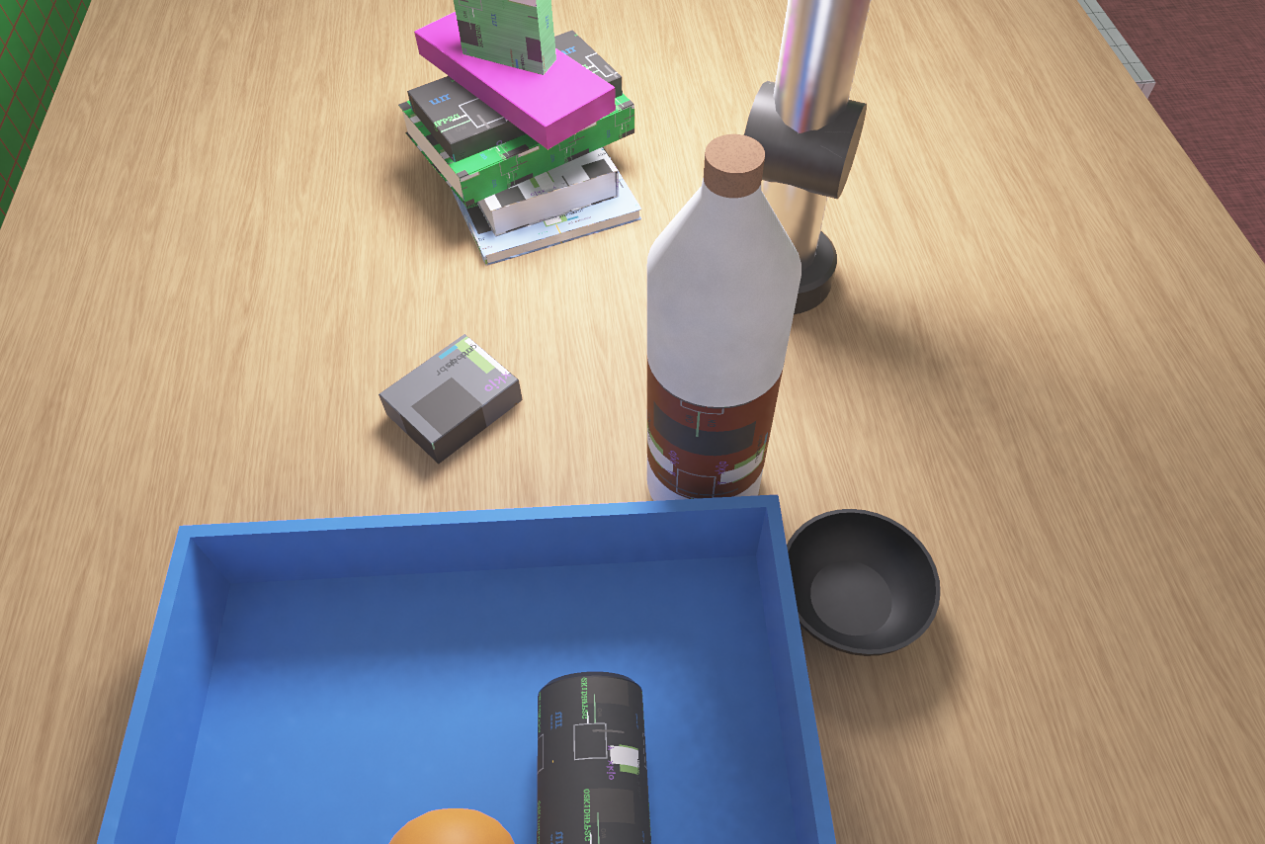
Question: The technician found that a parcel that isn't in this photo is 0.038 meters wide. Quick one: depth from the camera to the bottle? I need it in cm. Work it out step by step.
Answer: Real size ≈ 8.2 cm
Opposite edges: (648, 317), (792, 318)
Size in pixels = √((792 − 648)² + (318 − 317)²) = 144 px
Focal length ≈ 920 px
Distance from the camera = focal length × real size / size in pixels = 920 × 8.2 / 144 = 52.4 cm
